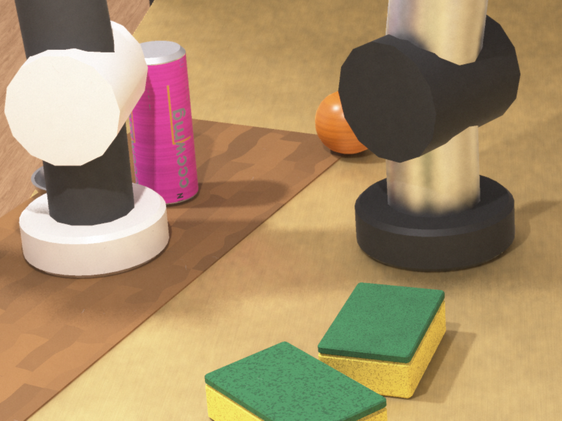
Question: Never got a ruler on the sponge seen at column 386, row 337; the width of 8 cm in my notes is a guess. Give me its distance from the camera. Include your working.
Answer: Real size ≈ 6.9 cm
Edges: (343, 306), (433, 354)
Apparent size = sqrt((433 - 343)^2 + (354 - 306)^2) = 102 px
Focal length ≈ 1690 px
Distance = focal length * real size / apparent size = 1690 * 6.9 / 102 = 114.3 cm
